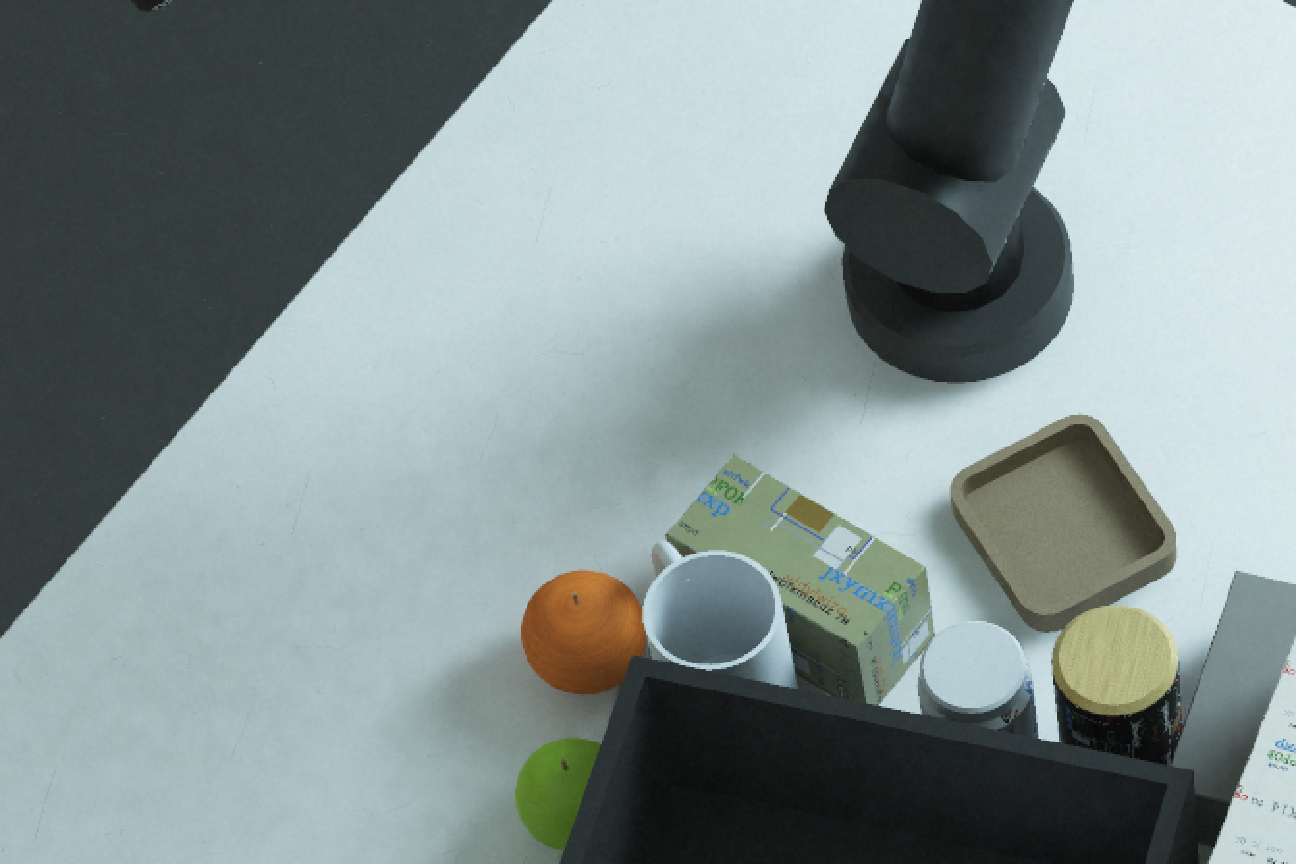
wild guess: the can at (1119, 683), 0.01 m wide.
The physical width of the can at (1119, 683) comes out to 0.06 m.
